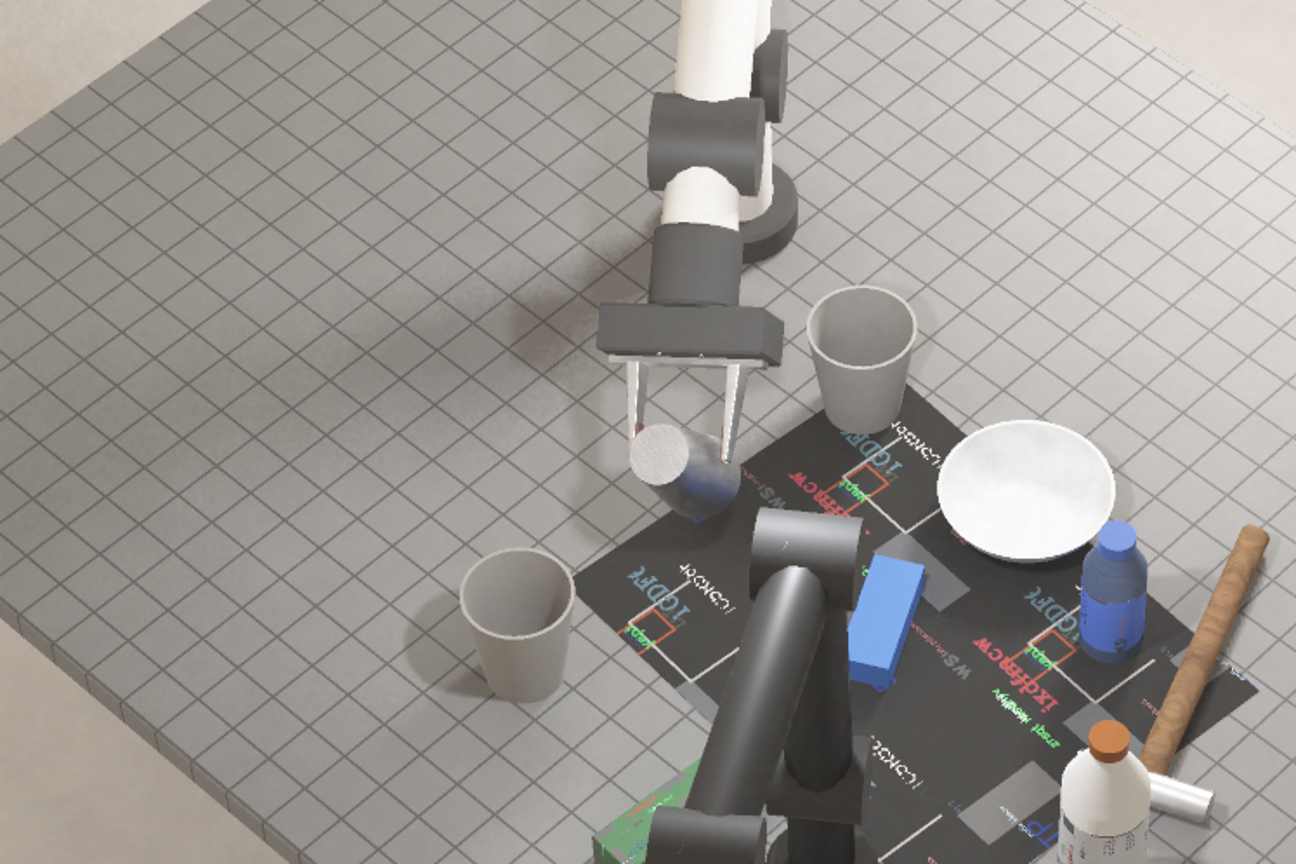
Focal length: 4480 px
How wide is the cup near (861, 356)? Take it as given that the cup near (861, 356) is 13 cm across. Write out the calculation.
Physical size = 13.0 cm (as stated)
Answer: 13.0 cm
